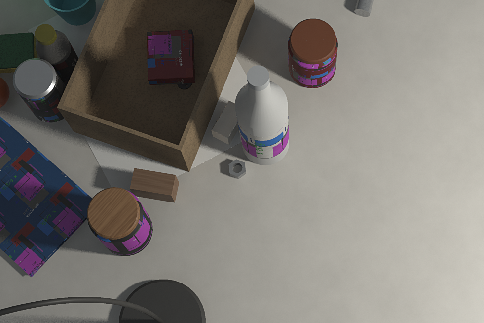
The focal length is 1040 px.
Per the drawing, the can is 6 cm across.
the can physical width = 6 cm
